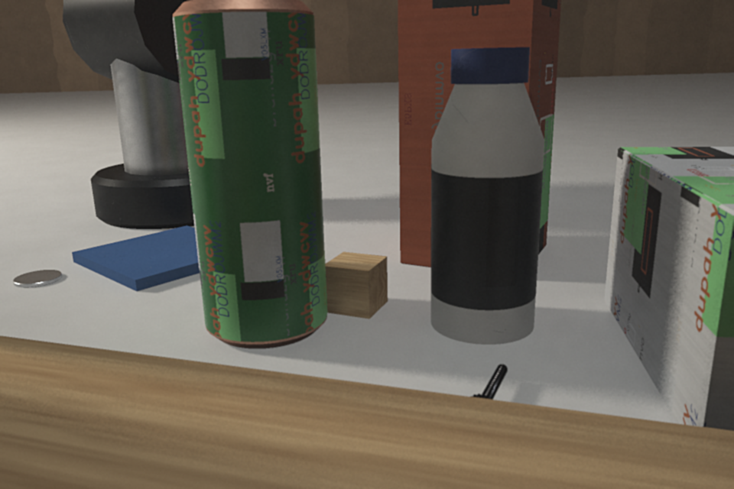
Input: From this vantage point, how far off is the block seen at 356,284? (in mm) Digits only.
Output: 279
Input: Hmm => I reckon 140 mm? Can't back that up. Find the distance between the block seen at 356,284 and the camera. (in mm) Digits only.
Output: 279
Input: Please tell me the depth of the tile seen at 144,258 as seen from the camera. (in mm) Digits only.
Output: 356
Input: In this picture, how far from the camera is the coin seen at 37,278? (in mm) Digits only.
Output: 341
